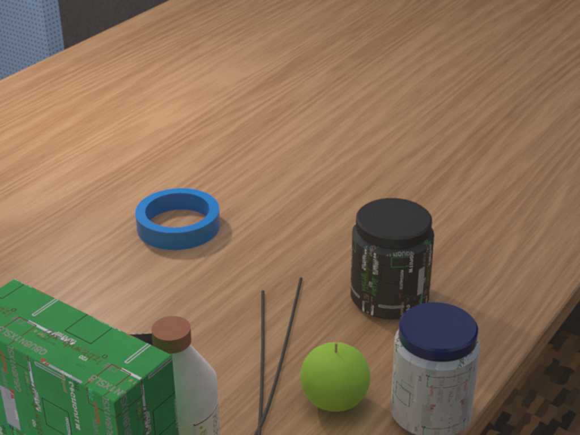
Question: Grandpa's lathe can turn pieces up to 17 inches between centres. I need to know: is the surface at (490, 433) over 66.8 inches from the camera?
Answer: Yes

